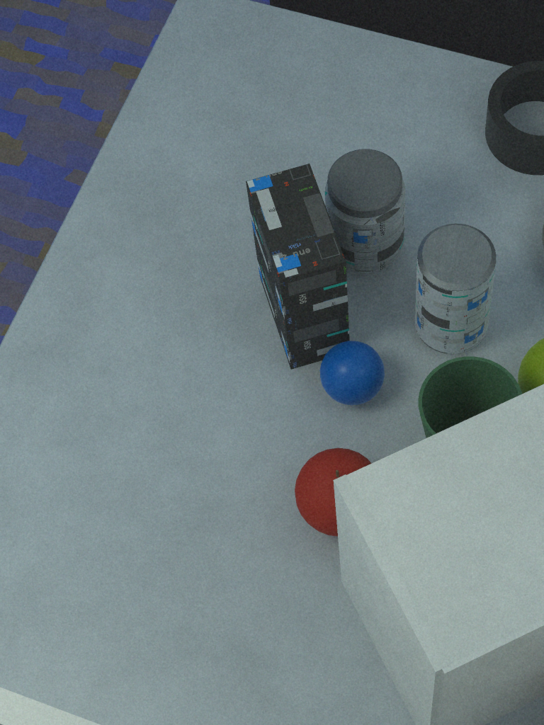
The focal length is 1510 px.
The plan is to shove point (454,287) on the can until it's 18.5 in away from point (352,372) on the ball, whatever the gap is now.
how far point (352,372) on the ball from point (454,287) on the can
4.6 in
